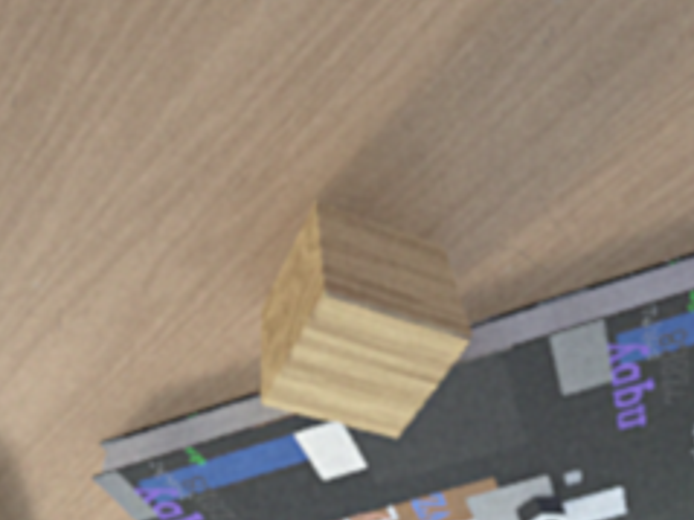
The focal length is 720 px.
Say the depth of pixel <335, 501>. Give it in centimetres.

23

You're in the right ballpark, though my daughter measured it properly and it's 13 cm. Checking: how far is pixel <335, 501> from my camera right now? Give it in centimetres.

13

